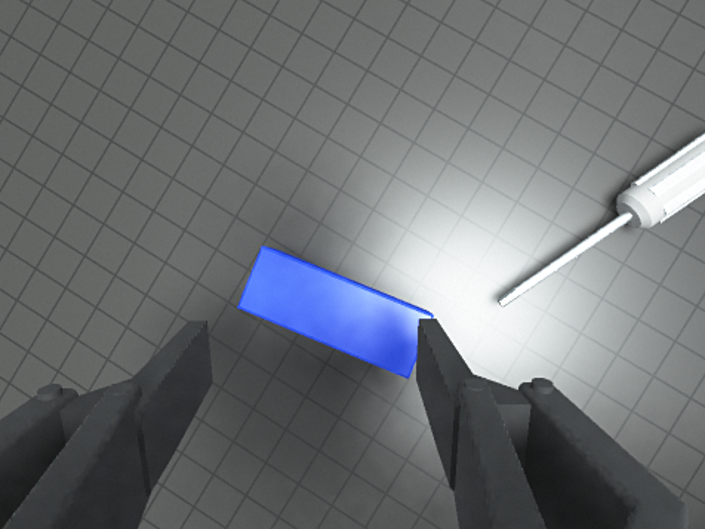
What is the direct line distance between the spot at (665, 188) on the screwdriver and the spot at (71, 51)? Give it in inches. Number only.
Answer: 12
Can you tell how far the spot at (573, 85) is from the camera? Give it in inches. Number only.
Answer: 9
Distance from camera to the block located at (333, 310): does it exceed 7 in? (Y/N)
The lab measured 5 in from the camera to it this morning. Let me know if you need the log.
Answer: N
